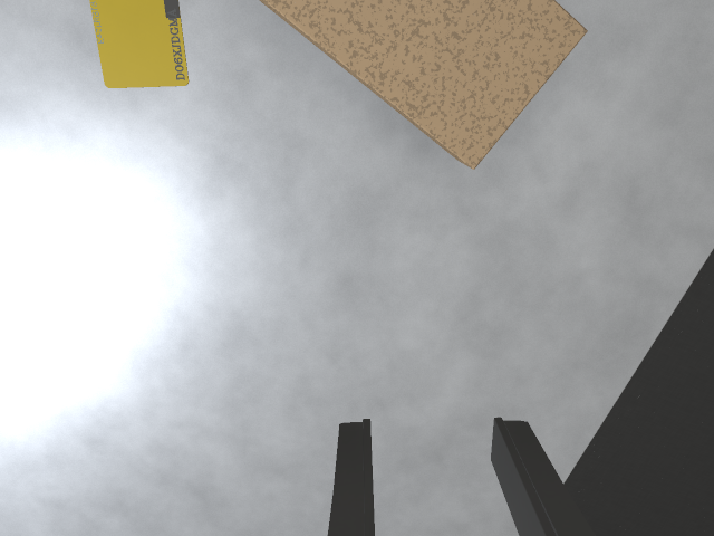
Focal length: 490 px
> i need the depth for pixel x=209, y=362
37.6 cm, roughly.
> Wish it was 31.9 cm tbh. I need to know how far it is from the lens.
It's about 37.6 cm away.
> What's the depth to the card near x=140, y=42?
Maybe 30.6 cm.
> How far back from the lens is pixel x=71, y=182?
Around 33.5 cm.
